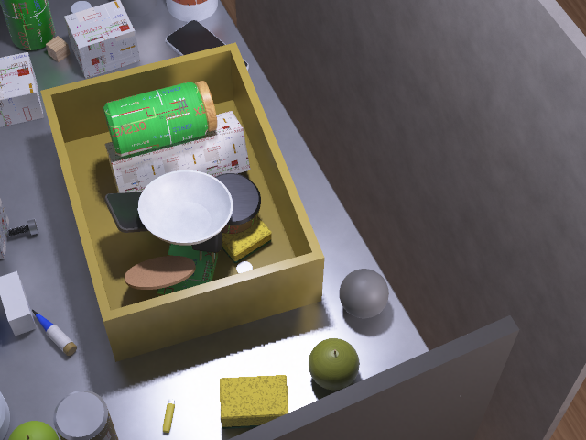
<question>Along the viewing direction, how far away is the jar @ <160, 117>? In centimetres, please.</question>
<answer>148.9</answer>
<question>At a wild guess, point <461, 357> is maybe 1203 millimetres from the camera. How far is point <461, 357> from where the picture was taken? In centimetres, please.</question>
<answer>117.1</answer>
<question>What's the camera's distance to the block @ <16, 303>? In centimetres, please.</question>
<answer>145.2</answer>
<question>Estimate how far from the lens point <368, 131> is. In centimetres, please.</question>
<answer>214.3</answer>
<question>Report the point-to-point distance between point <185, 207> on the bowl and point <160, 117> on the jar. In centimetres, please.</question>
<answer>13.1</answer>
